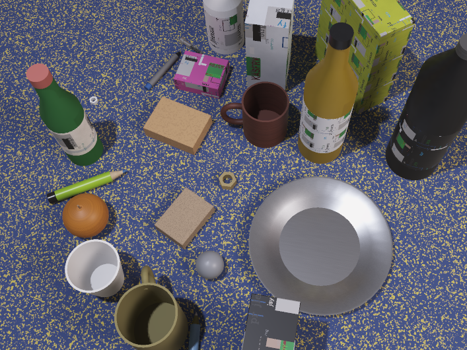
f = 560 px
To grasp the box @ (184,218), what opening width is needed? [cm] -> Around 8 centimeters
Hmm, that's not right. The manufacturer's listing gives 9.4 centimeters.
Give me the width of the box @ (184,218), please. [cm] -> 9.4 centimeters
